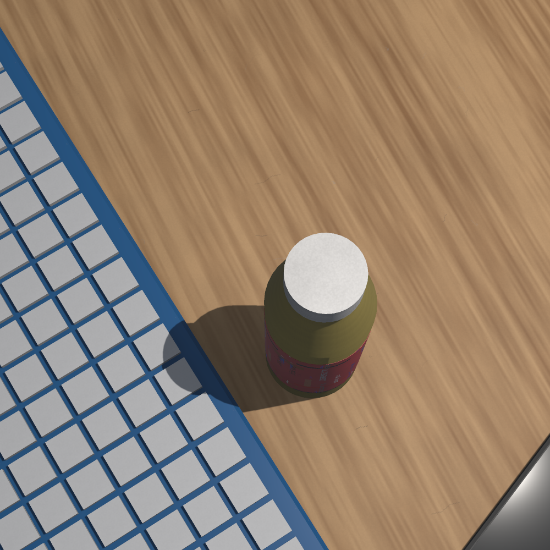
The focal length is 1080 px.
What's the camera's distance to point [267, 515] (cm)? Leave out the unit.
47.7
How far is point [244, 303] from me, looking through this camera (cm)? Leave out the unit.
52.1
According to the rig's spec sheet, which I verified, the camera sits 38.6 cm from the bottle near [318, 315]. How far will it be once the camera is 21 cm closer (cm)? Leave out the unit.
17.6
